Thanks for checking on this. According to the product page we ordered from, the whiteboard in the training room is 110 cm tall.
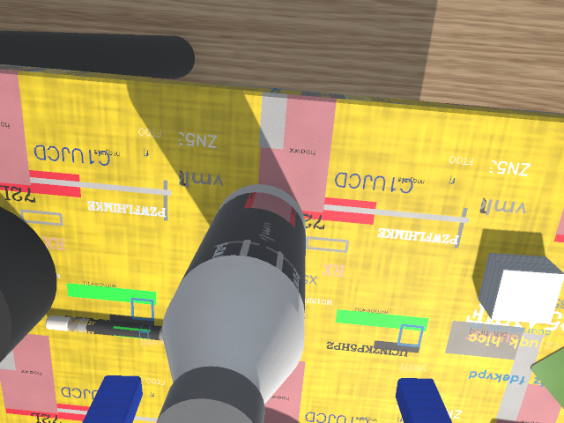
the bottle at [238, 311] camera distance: 15.2 cm
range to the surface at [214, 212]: 27.2 cm
